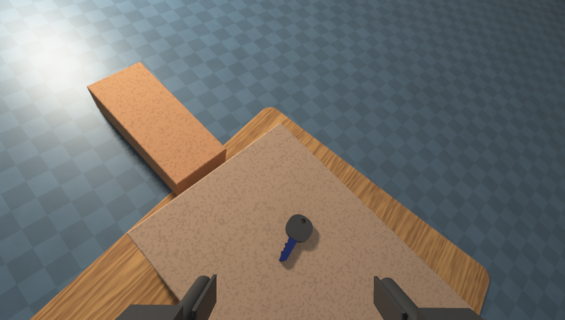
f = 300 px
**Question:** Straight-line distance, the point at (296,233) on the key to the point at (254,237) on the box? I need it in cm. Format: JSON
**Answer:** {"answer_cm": 3.3}

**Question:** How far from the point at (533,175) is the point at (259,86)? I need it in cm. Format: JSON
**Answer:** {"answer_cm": 43.8}

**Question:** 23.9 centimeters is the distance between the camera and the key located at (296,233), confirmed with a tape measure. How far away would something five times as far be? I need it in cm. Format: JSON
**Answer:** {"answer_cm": 119.5}

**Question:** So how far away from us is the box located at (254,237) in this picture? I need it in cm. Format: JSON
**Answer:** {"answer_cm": 23.4}

